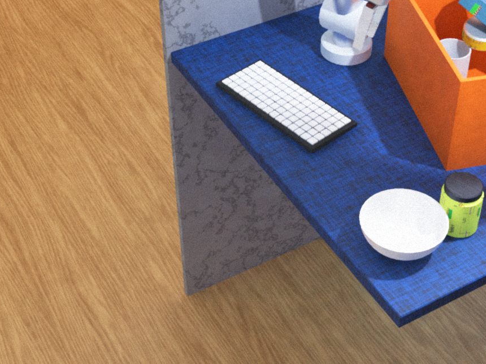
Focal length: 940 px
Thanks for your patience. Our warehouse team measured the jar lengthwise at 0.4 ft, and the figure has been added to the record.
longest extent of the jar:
0.4 ft
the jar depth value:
5.5 ft
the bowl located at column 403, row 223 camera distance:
5.8 ft
